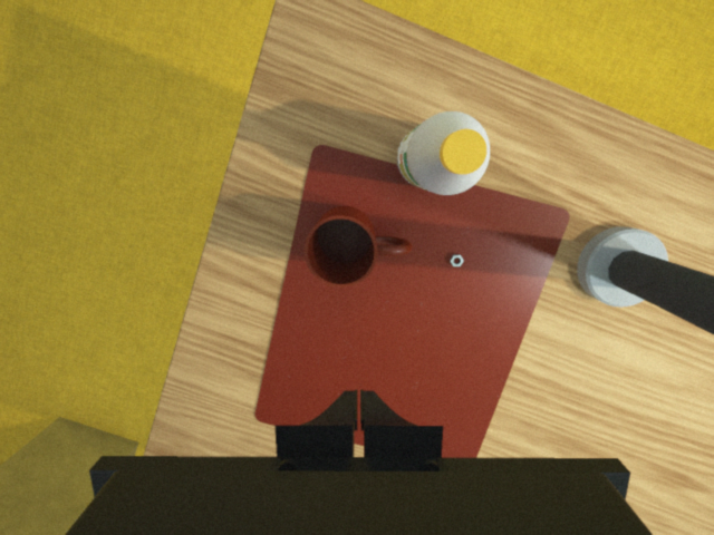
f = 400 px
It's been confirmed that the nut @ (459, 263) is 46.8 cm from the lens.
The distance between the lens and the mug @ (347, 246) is 46.7 cm.
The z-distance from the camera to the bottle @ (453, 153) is 27.7 cm.
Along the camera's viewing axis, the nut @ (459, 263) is 46.8 cm out.
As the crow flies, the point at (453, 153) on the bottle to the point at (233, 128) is 104.6 cm.
